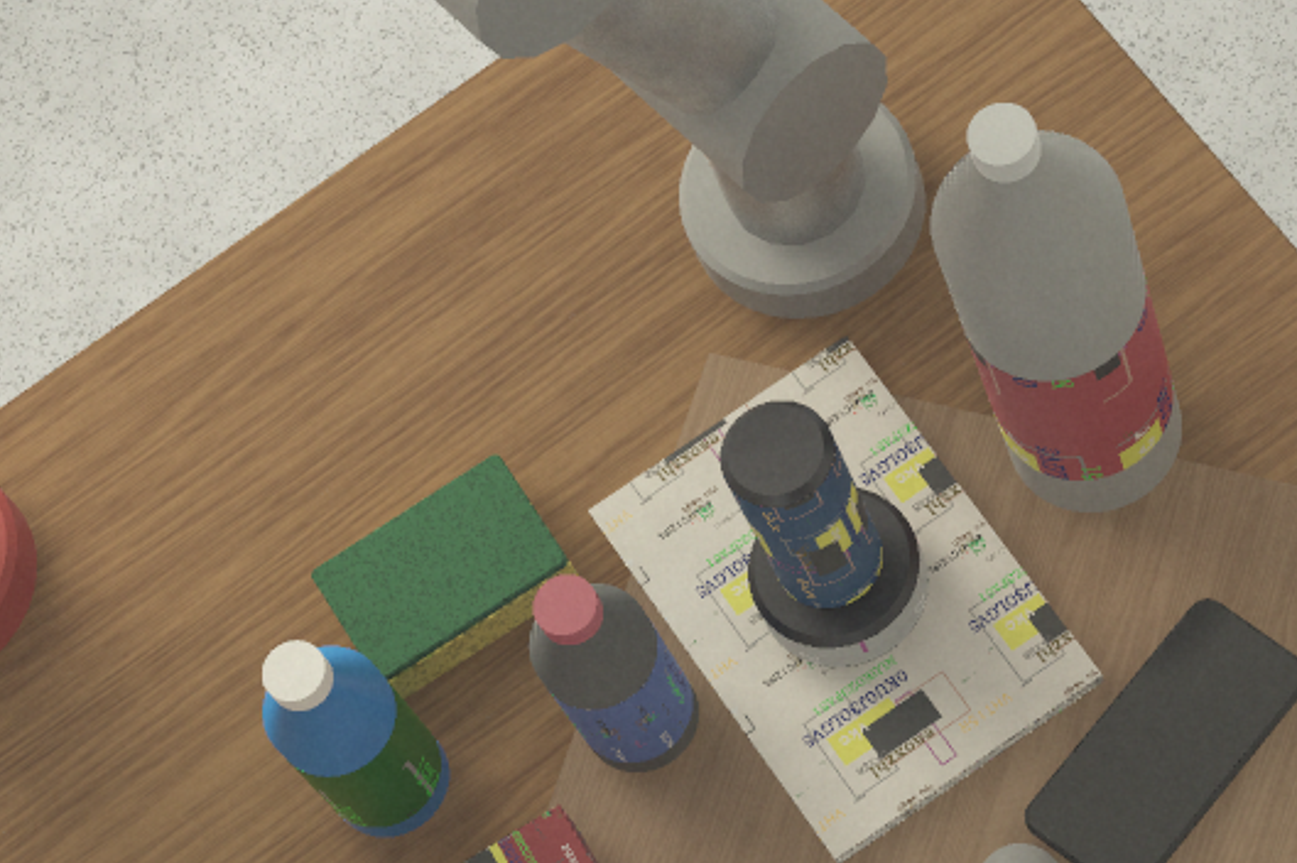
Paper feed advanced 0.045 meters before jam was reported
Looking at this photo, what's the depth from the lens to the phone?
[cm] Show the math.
Actual span ~ 14.4 cm
Edge pixels: (1074, 861), (1259, 633)
Span in the image = sqrt((1259 - 1074)**2 + (861 - 633)**2) = 294 px
Focal length ~ 4030 px
Distance = focal length * actual span / span in the image = 4030 * 14.4 / 294 = 197.4 cm
